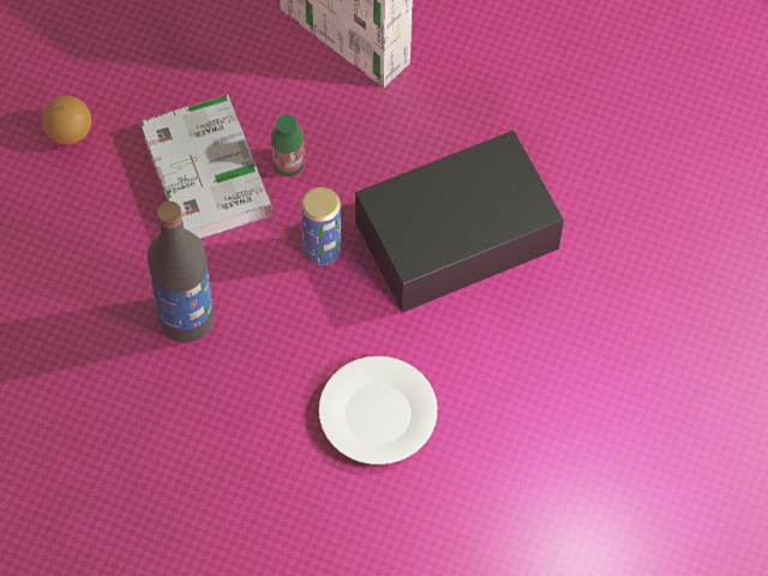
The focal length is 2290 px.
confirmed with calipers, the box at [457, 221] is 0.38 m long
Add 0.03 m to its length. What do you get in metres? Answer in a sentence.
That would be 0.41 m.

